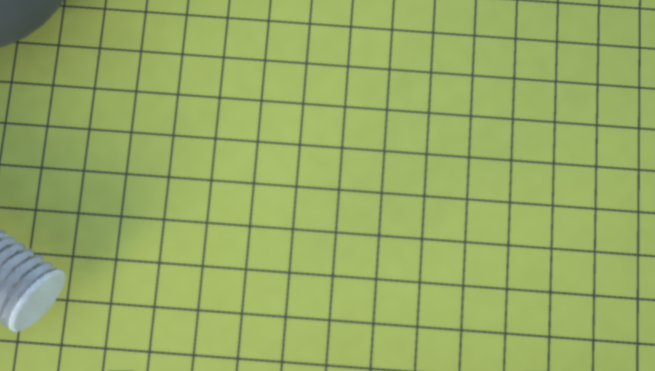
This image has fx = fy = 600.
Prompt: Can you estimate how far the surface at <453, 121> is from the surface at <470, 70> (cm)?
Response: approximately 1.7cm

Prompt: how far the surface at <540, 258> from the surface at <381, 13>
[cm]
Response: approximately 9cm

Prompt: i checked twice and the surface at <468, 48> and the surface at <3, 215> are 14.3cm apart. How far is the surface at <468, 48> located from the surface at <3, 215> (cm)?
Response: 14.3cm

